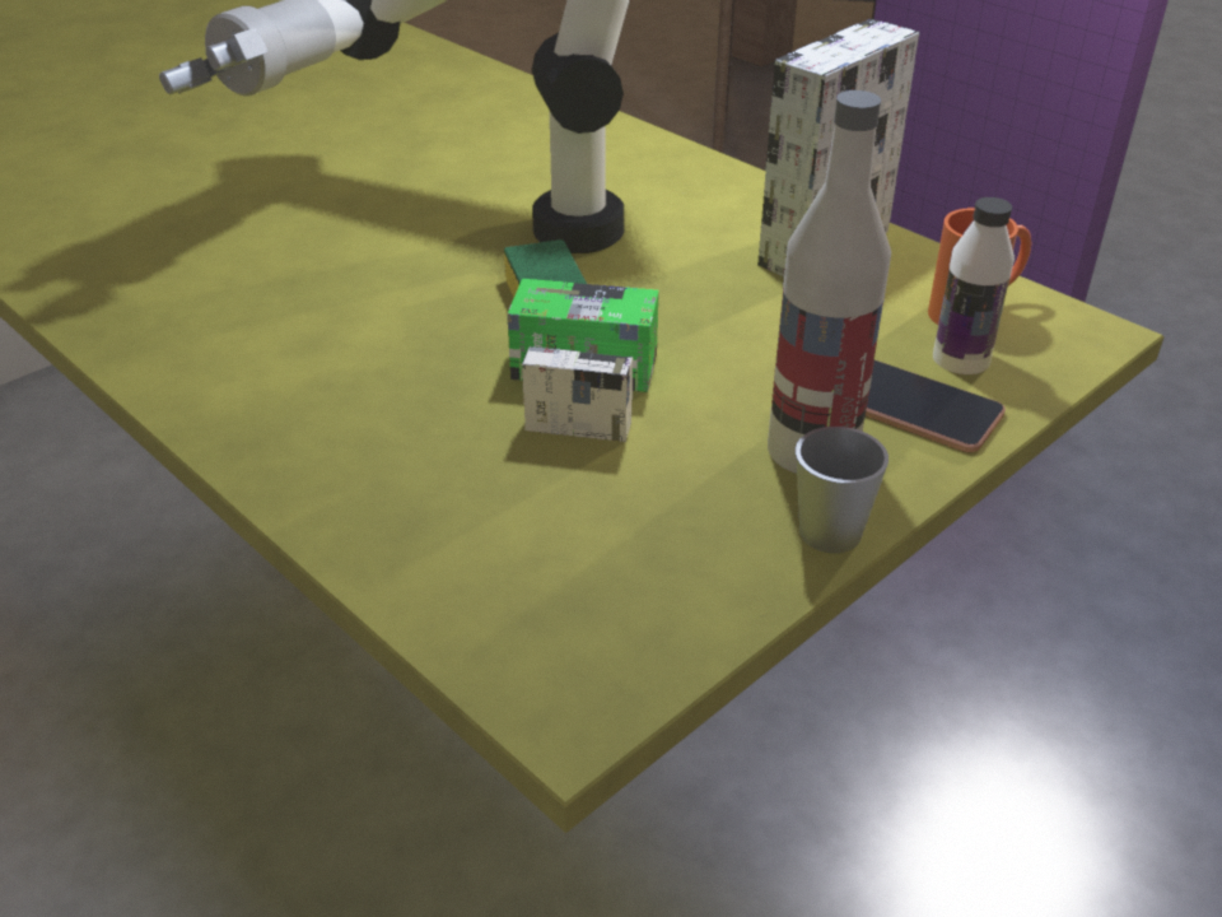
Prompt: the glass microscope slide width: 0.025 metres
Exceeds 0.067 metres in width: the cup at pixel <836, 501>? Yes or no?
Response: no

